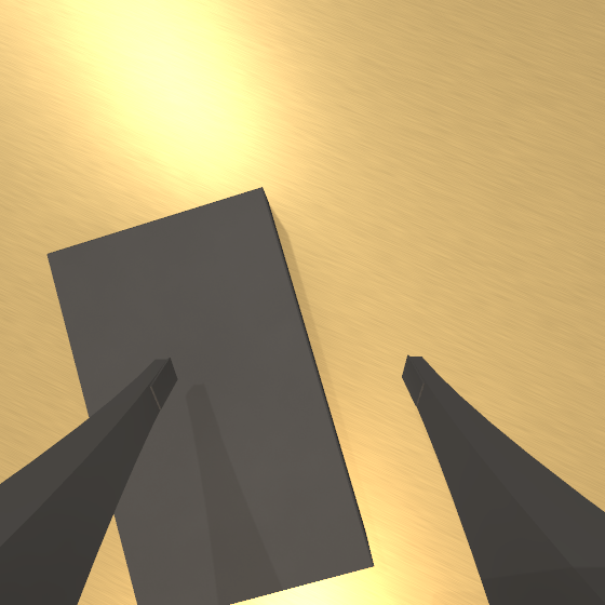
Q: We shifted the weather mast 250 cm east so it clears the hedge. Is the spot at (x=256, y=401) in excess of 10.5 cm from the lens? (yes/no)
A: yes
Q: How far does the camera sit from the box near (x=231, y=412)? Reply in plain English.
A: Around 12.4 cm.
